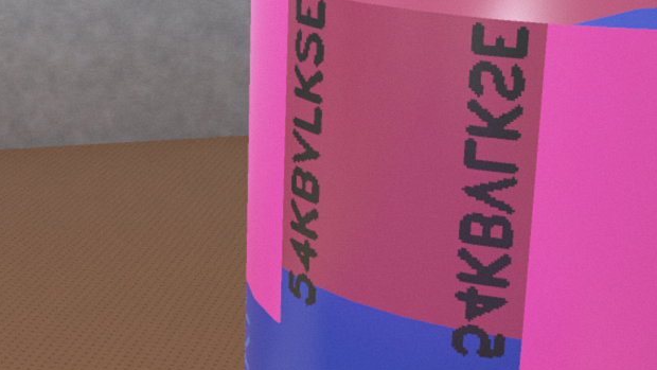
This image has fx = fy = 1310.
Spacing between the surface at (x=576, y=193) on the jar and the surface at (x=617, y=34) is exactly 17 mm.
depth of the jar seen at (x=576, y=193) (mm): 136
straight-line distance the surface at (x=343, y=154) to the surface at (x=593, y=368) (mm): 36
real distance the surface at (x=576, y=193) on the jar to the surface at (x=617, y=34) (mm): 17
